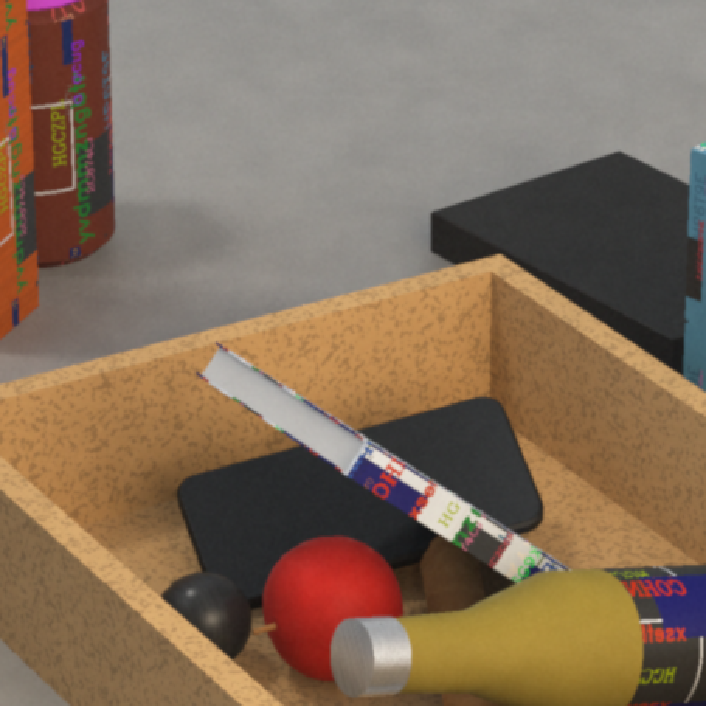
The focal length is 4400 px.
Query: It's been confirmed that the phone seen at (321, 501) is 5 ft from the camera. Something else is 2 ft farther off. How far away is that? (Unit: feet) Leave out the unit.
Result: 7
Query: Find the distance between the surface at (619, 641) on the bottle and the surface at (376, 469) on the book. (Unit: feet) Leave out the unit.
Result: 0.3
